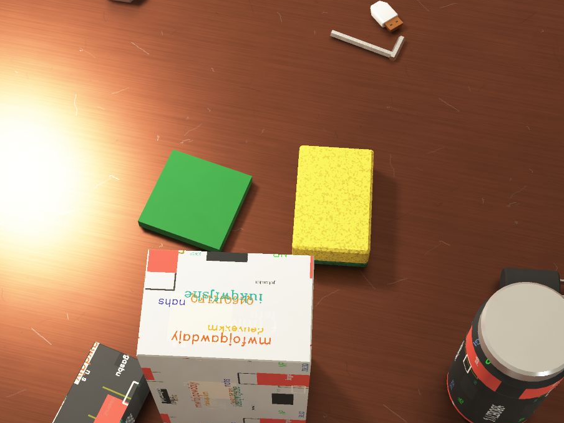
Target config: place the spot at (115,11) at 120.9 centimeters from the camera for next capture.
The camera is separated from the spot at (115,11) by 89.2 centimeters.
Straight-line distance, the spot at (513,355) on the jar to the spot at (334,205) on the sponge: 21.1 centimeters.
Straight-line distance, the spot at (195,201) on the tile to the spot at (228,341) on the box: 24.7 centimeters.
